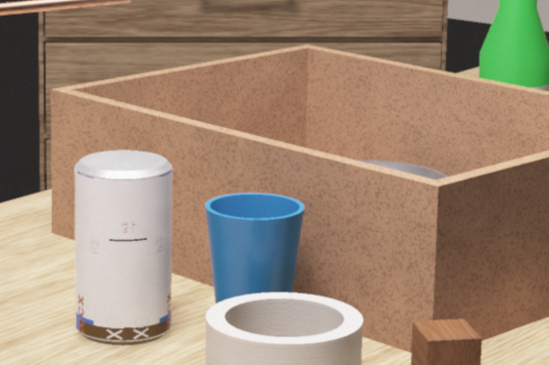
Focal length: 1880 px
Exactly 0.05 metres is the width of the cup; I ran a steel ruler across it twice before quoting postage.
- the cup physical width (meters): 0.05
